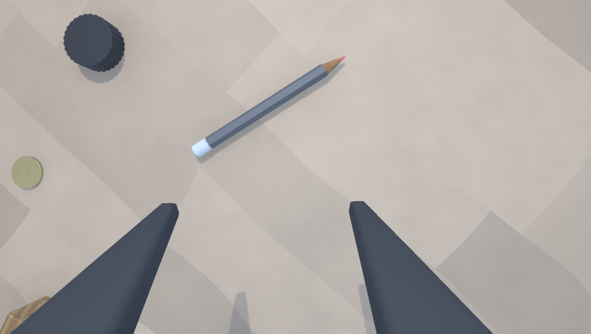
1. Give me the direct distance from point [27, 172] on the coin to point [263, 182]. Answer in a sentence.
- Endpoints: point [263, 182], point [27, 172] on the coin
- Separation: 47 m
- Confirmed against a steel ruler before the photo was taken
About 0.179 m, going by the photo. Is 47 m a typo?
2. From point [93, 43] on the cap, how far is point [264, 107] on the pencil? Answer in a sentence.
They're about 0.128 m apart.
